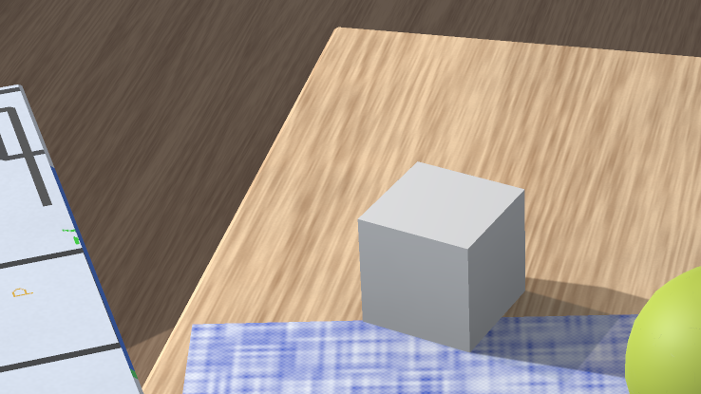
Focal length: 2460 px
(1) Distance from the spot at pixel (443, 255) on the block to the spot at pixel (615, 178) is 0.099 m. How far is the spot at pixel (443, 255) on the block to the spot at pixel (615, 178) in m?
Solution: 0.099 m
